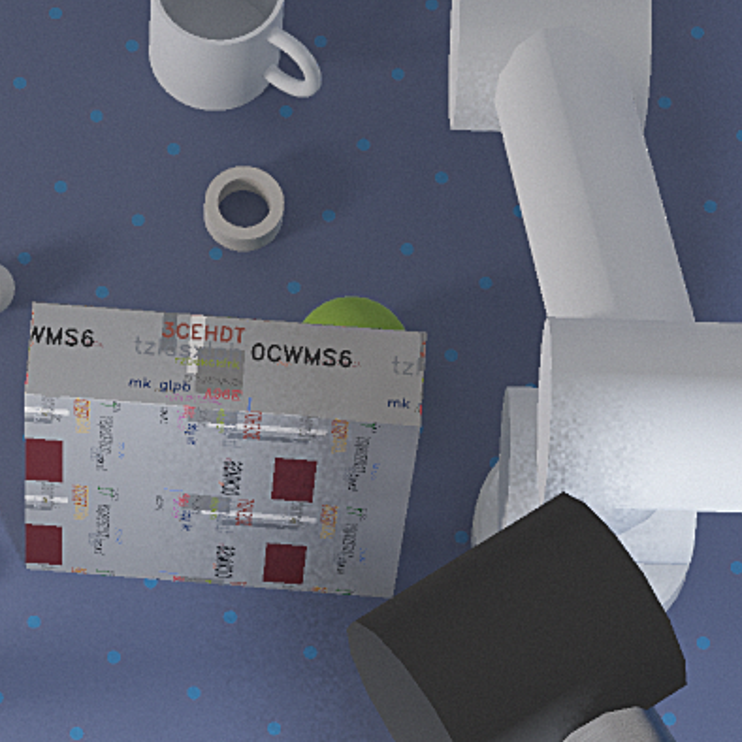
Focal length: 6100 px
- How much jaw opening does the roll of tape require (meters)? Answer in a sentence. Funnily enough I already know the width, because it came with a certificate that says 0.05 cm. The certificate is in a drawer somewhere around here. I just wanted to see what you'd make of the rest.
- About 0.05 m, going by the photo. Is 0.05 cm a typo?
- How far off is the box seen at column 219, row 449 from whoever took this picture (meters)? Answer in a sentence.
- The camera is 3.34 m from the box seen at column 219, row 449.
